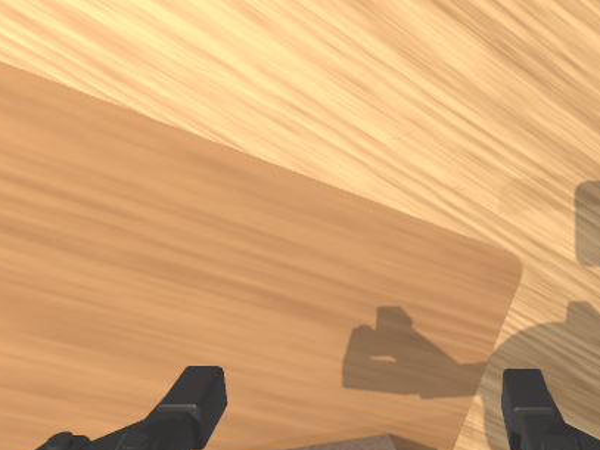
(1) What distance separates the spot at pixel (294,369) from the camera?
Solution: 28 centimetres
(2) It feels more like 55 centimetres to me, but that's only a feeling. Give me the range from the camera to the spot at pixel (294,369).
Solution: 28 centimetres
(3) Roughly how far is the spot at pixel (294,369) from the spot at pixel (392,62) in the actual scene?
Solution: 16 centimetres
